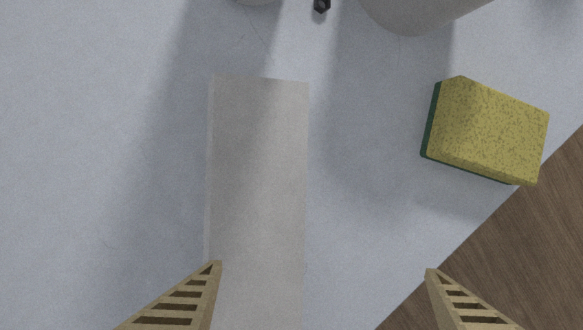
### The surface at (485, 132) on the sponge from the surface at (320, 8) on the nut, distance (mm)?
135 millimeters or so.

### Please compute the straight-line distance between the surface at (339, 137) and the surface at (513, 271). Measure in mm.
Straight line: 1255 millimeters.

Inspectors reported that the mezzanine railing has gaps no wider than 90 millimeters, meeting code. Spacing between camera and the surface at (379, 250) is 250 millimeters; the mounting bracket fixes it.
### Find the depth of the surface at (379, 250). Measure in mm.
The stated value is 250 millimeters.

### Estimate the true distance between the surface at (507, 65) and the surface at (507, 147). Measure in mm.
74 millimeters

